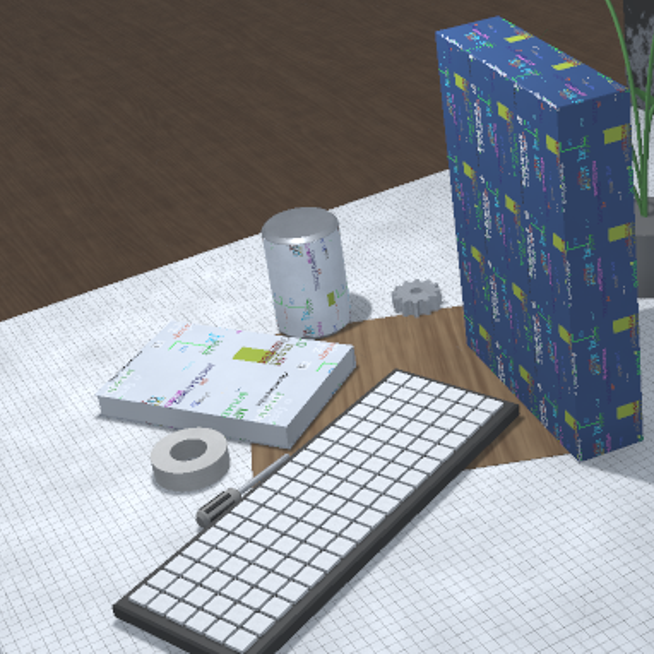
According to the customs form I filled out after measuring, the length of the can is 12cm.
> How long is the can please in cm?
12
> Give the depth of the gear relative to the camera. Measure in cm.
133.6
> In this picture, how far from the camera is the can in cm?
128.8
